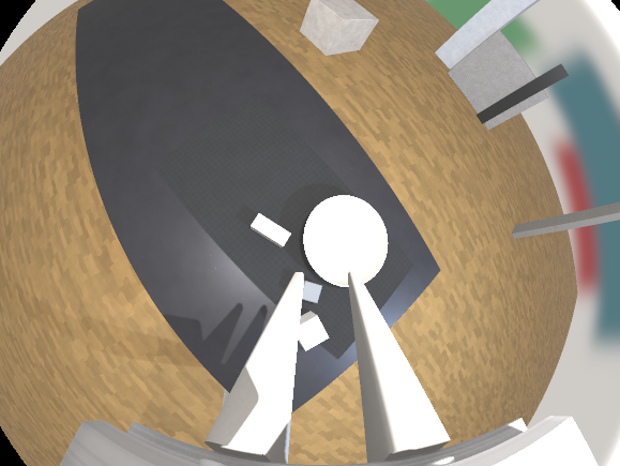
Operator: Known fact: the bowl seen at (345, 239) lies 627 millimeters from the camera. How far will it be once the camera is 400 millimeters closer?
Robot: 227 millimeters
